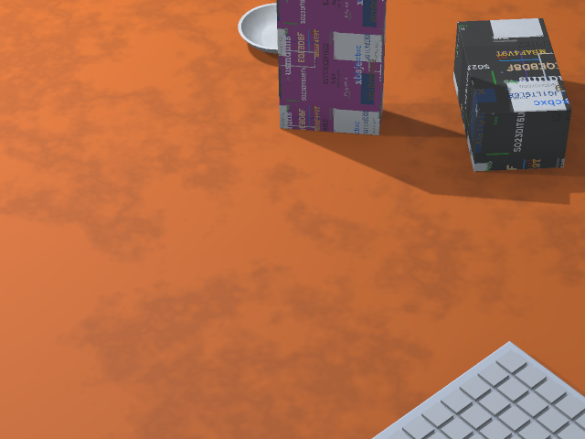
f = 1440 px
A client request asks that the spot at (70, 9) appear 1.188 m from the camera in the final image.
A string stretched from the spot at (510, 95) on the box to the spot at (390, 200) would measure 0.134 m.
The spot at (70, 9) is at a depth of 1.432 m.
